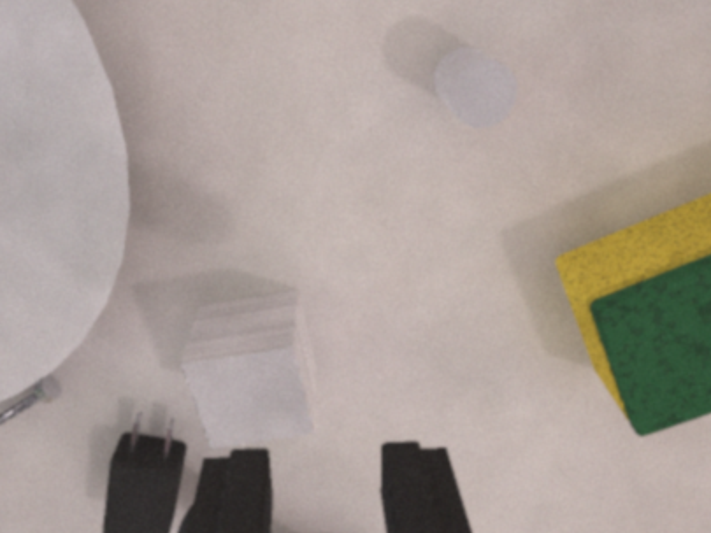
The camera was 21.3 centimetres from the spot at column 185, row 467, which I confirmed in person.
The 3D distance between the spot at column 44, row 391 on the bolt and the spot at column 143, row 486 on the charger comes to 4.4 centimetres.
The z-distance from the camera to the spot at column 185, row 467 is 21.3 centimetres.
